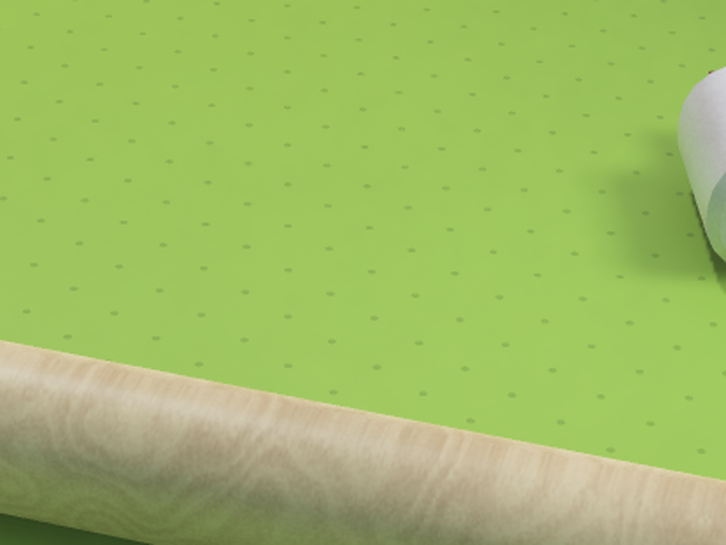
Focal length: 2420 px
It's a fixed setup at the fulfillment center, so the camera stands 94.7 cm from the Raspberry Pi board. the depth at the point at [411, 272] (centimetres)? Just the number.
42.4

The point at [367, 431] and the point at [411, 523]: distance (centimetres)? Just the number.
1.5

